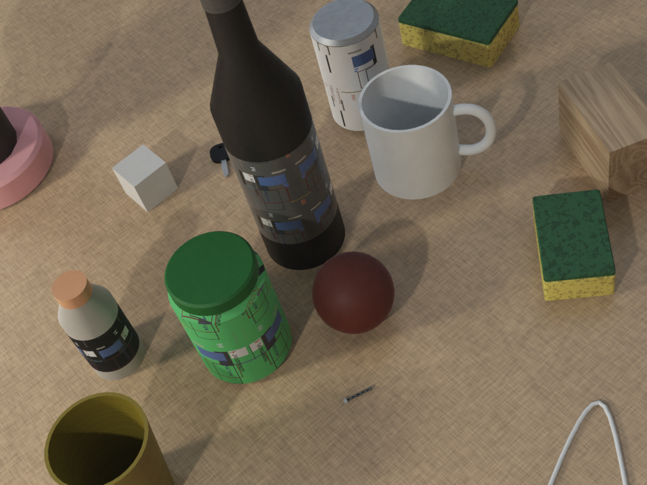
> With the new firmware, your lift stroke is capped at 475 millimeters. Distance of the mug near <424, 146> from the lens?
893 millimeters
